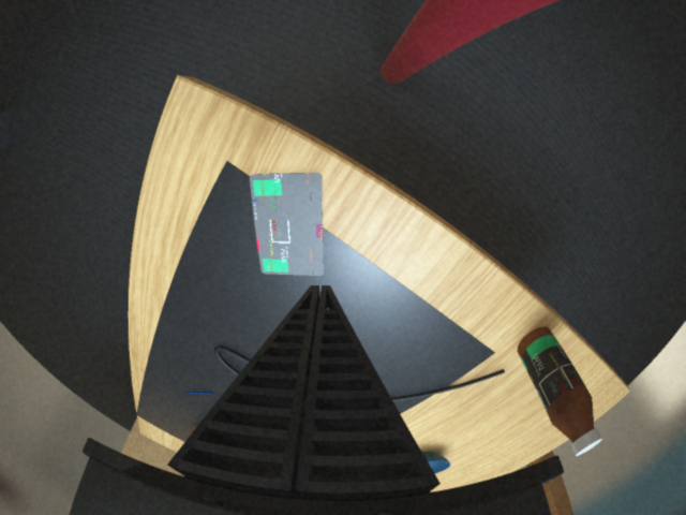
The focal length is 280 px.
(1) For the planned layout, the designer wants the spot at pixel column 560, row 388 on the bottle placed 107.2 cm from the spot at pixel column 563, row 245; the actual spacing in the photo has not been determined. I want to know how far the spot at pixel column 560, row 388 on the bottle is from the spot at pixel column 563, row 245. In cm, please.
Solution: Approximately 127.9 cm.
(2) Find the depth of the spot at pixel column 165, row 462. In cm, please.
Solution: Approximately 91.1 cm.
